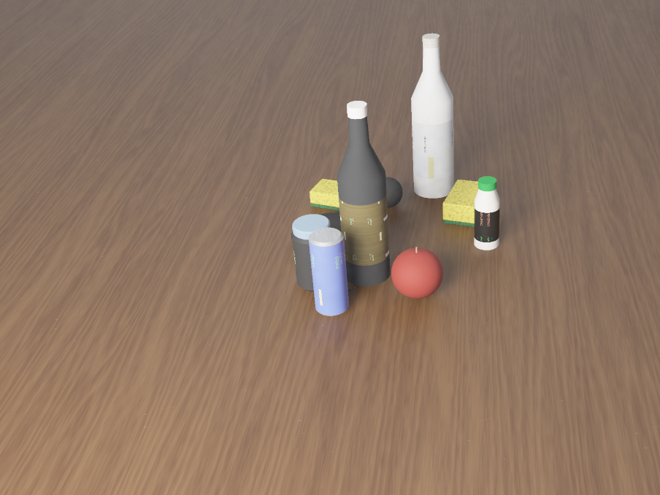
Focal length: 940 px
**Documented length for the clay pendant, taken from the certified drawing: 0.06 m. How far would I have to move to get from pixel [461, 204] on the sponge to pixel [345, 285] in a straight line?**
0.32 m

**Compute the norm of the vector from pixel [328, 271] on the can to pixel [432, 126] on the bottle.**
0.42 m

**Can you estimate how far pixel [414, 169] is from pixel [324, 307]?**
0.43 m

